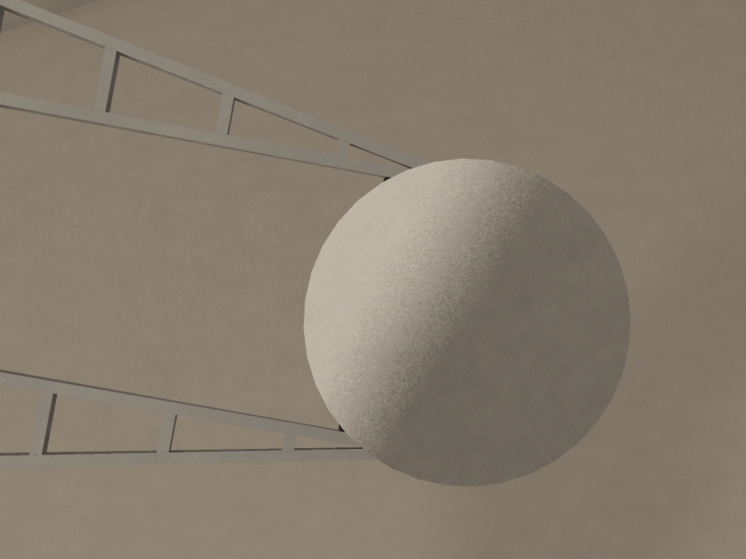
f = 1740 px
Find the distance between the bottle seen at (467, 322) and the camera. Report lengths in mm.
The distance between the lens and the bottle seen at (467, 322) is 318 mm.
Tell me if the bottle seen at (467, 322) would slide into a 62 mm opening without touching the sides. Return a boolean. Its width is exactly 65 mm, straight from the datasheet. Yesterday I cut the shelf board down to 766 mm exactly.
False
